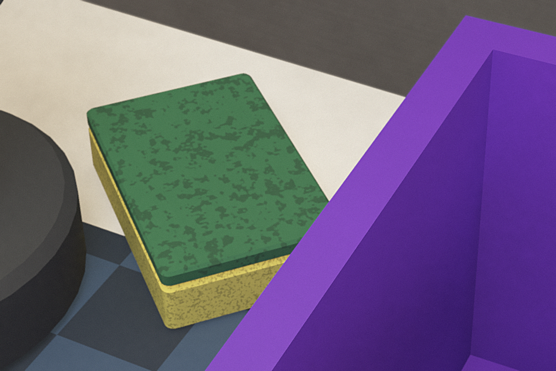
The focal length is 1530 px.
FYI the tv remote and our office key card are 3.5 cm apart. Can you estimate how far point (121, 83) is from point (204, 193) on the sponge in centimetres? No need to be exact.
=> 11
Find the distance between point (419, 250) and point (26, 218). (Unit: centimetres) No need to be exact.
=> 15
